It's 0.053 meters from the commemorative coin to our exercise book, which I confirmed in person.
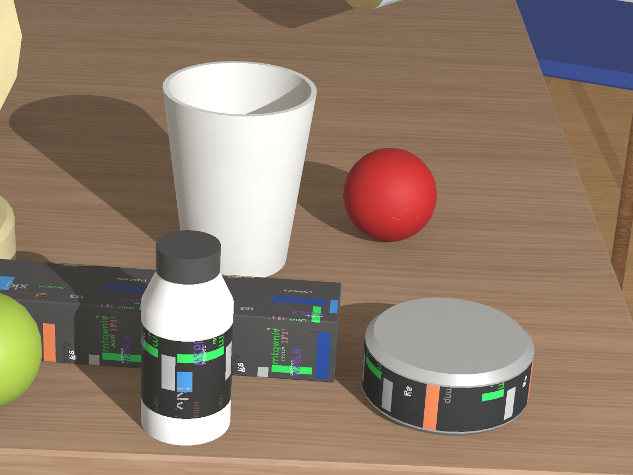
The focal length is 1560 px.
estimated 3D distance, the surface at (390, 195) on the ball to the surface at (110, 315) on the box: 0.204 meters.
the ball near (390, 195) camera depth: 0.918 meters.
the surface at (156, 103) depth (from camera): 1.139 meters.
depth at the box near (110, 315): 0.793 meters.
